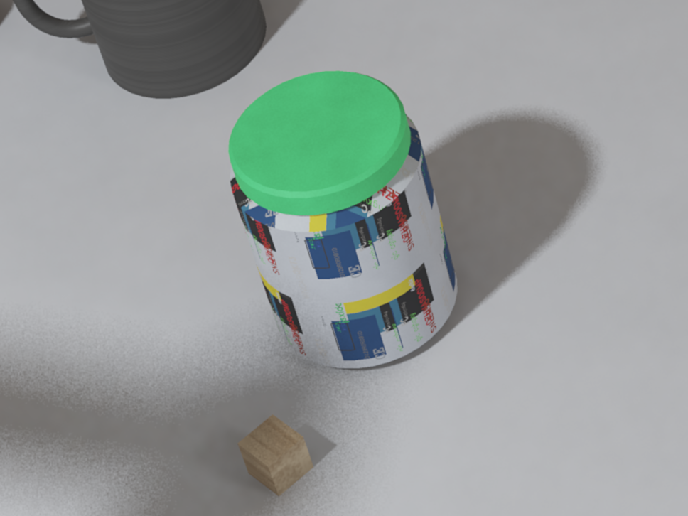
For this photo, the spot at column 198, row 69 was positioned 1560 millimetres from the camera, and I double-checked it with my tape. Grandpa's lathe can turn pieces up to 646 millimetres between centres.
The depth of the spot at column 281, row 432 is 1343 millimetres.
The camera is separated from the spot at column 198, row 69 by 1560 millimetres.
